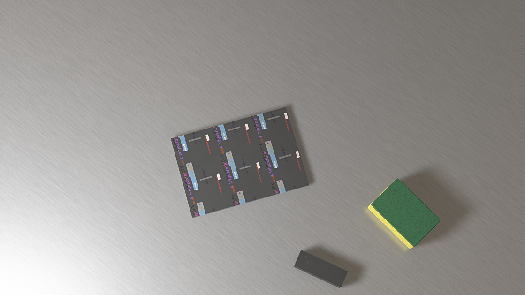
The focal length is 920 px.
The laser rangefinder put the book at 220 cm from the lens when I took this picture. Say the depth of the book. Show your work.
Distance from the camera: about 220.0 cm, as given
There's nothing to calculate: the depth is 220.0 cm.
